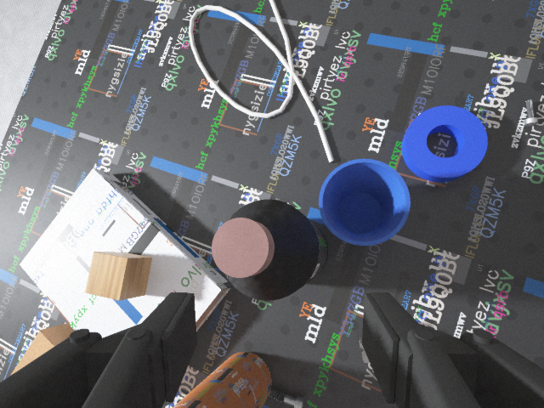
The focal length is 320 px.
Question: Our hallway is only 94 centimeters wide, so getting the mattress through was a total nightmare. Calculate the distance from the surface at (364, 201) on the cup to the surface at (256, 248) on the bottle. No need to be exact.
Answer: 19 centimeters.

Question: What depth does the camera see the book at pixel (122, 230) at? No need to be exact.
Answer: 35 centimeters.

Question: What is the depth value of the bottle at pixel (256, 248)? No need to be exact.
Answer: 16 centimeters.

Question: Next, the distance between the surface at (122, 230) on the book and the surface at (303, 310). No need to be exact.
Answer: 21 centimeters.

